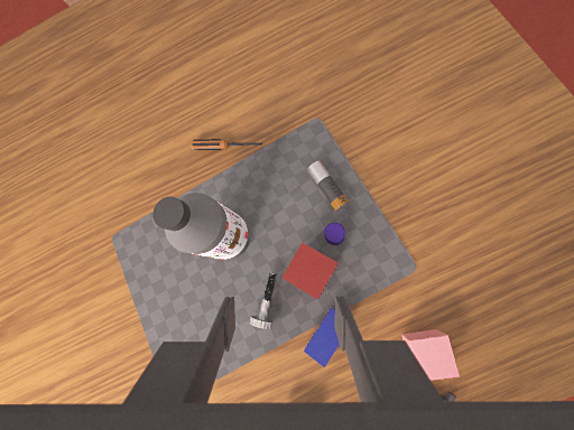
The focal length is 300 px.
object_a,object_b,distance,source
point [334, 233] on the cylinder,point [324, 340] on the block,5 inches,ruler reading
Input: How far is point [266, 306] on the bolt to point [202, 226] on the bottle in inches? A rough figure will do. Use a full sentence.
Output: Taking depth into account, point [266, 306] on the bolt and point [202, 226] on the bottle are 6 inches apart.
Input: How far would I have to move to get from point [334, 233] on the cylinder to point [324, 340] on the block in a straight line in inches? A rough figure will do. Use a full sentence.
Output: The straight-line distance between point [334, 233] on the cylinder and point [324, 340] on the block is 5 inches.
